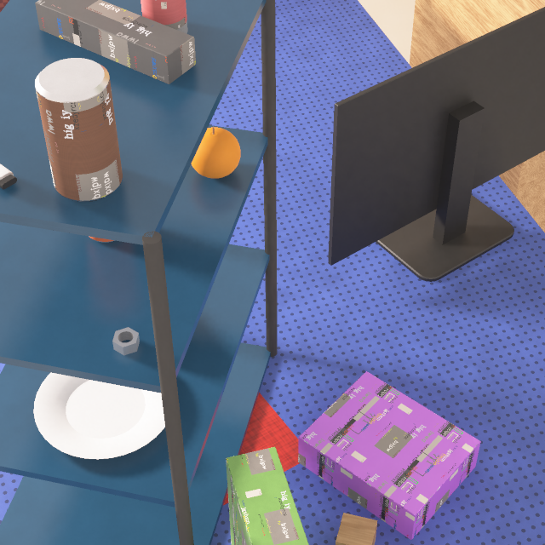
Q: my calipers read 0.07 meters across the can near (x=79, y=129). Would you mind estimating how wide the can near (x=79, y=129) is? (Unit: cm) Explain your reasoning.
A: Real span ≈ 7.0 cm (given)
Answer: 7.0 cm
